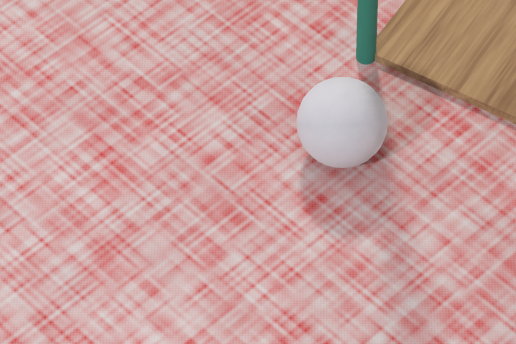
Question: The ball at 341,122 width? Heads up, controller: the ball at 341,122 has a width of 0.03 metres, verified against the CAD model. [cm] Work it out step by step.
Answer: Actual span = 3.0 cm (from the question)
No estimate is needed, so the answer is 3.0 cm.
